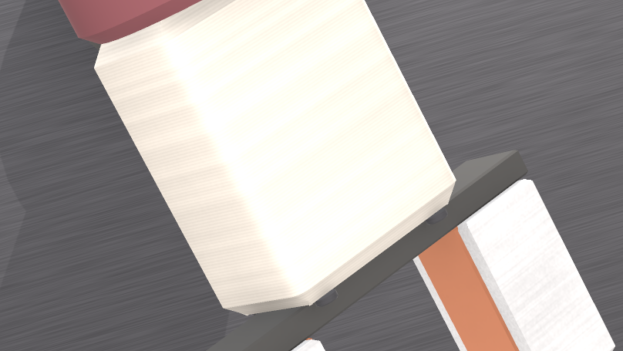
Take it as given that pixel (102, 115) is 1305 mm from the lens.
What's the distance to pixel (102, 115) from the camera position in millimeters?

1305 mm

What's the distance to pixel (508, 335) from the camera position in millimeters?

about 670 mm

